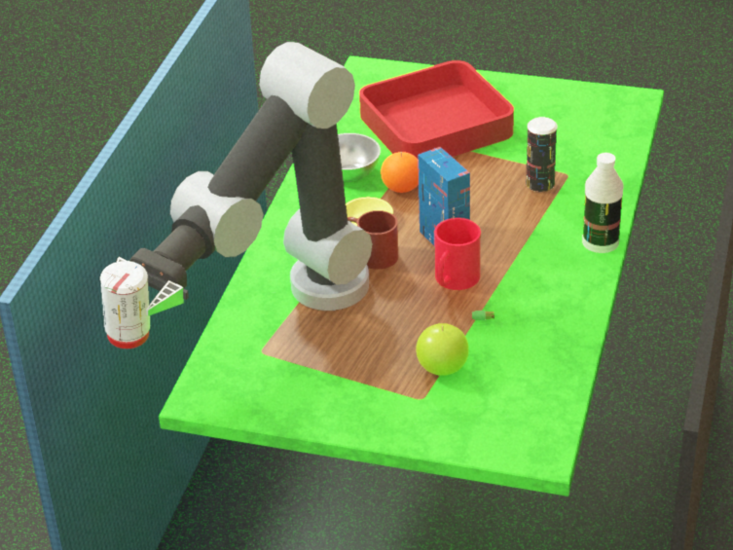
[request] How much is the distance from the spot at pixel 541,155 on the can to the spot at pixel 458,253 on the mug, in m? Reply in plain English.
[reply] Straight-line distance, the spot at pixel 541,155 on the can to the spot at pixel 458,253 on the mug: 0.32 metres.
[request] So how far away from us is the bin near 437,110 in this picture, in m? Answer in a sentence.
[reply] The distance from the camera to the bin near 437,110 is 3.27 metres.
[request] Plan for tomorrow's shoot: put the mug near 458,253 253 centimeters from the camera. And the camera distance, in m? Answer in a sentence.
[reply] Along the camera's viewing axis, the mug near 458,253 is 2.78 metres out.
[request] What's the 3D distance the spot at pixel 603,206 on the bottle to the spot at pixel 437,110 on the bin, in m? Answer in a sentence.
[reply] A straight line from the spot at pixel 603,206 on the bottle to the spot at pixel 437,110 on the bin would be 0.55 metres long.
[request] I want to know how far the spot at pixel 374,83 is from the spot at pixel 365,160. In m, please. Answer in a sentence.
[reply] Measured point to point, the spot at pixel 374,83 and the spot at pixel 365,160 are 0.21 metres apart.
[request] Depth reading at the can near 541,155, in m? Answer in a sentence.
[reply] The camera sees the can near 541,155 at a depth of 2.99 metres.
